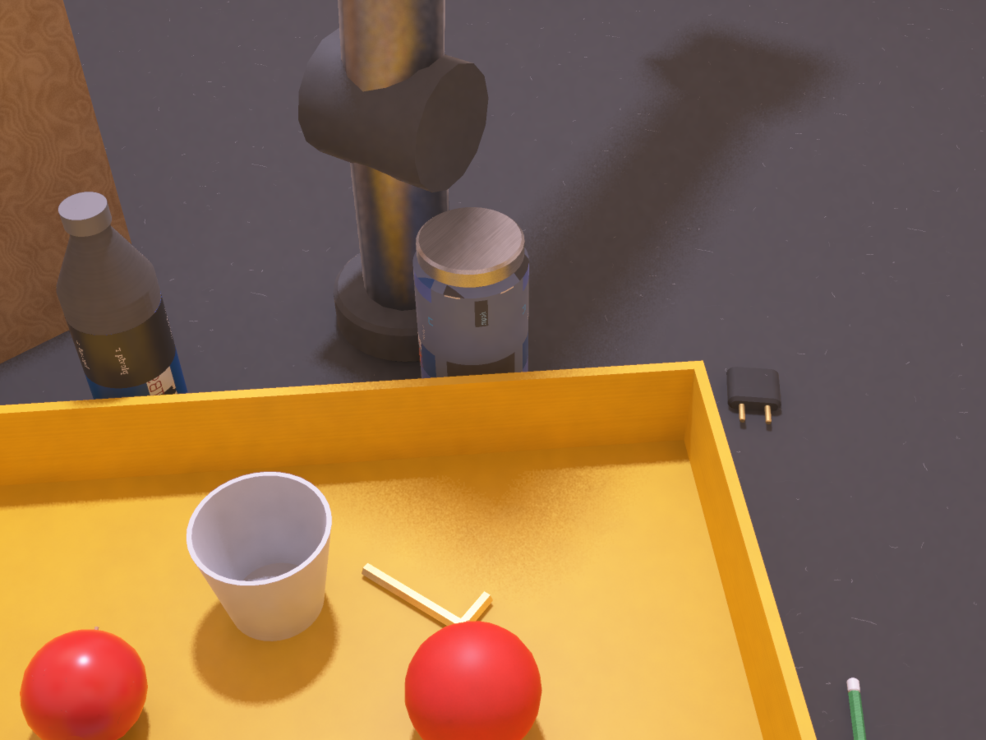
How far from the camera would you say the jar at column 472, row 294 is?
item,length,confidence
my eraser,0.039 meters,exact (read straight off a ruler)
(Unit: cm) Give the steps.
True size: about 11.8 cm
Edge pixels: (467, 207), (478, 374)
Size in pixels = sqrt((478 - 467)^2 + (374 - 207)^2) = 167 px
Focal length: about 1190 px
Depth = focal length * true size / size in pixels = 1190 * 11.8 / 167 = 84.1 cm
